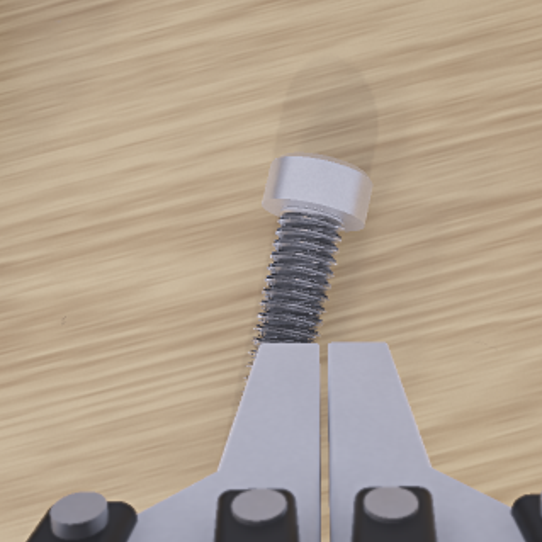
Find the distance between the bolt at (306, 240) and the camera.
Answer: The bolt at (306, 240) sits about 225 mm away.
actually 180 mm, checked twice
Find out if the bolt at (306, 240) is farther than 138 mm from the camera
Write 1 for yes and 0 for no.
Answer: 1
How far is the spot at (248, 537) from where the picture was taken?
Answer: That's 52 mm.
